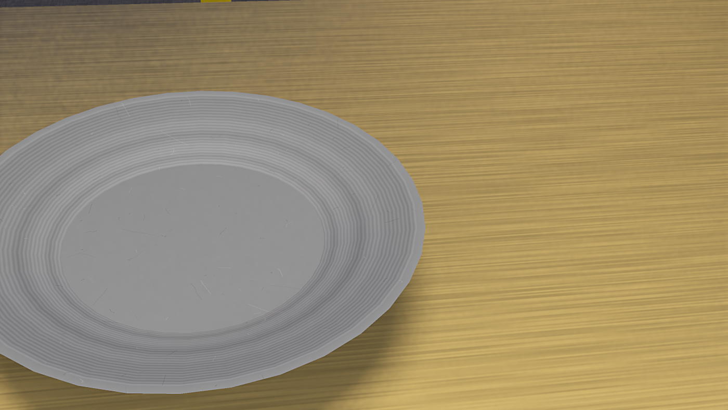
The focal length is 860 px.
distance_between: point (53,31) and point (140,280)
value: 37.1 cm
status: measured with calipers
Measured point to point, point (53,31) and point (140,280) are 37.1 cm apart.
